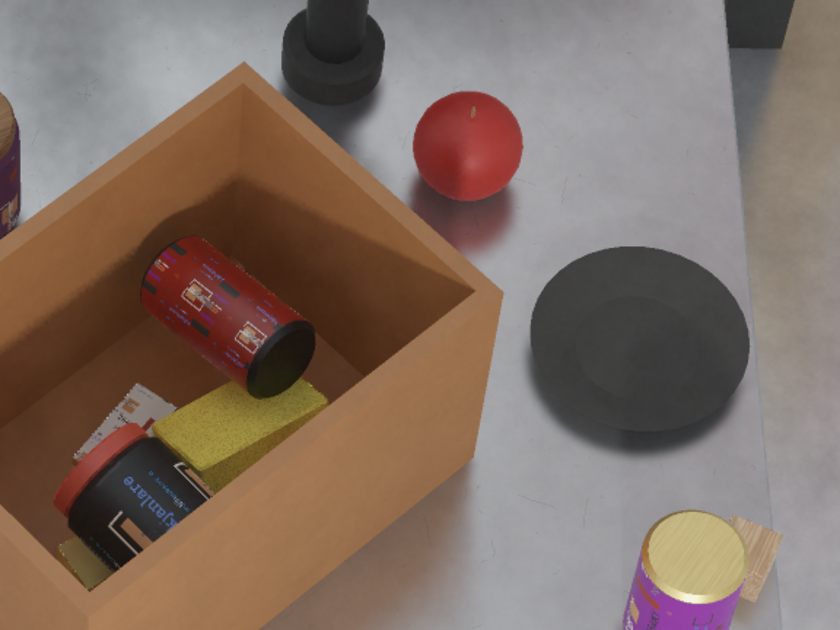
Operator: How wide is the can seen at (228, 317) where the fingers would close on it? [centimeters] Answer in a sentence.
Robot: I'd estimate 6 cm.
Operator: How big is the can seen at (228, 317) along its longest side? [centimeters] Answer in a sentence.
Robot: My estimate is 13 cm.
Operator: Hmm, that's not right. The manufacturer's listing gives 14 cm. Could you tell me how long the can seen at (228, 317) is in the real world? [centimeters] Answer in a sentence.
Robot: That's given as 14 cm.
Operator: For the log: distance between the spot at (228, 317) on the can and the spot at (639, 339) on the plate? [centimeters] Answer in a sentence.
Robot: I get 36 cm.
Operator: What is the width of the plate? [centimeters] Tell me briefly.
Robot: 17 cm
